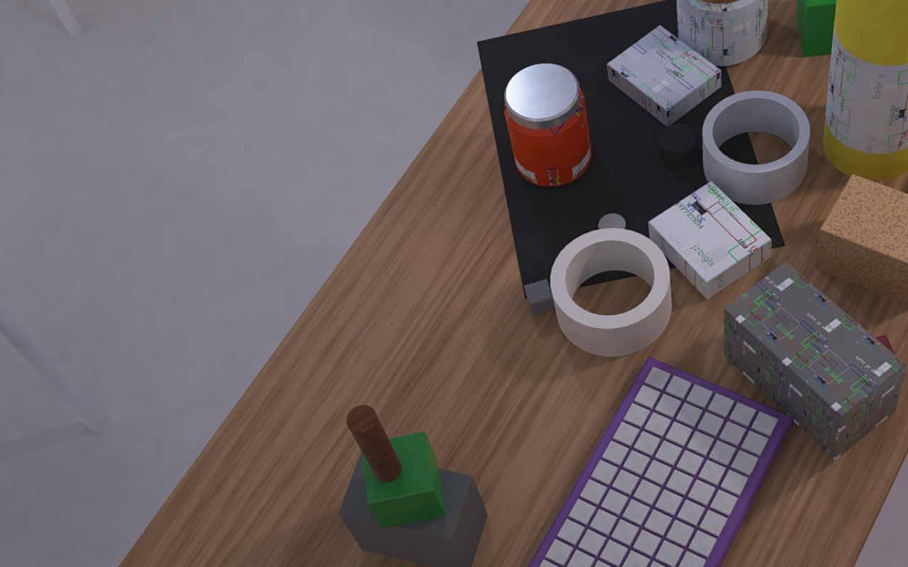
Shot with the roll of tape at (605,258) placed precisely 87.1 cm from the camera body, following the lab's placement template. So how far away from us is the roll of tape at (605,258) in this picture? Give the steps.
Distance from the camera ≈ 87.1 cm (from the question)
So the depth is 87.1 cm.
